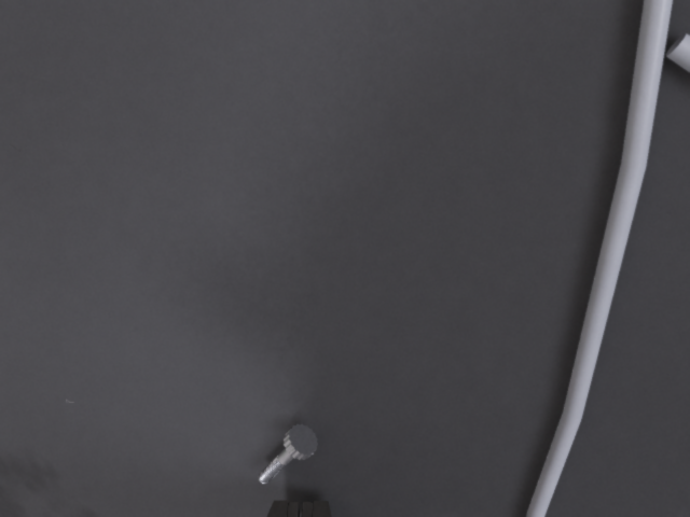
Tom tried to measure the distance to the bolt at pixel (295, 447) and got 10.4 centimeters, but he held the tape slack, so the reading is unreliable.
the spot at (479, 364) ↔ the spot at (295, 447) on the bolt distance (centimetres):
4.4
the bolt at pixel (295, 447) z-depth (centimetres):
11.8
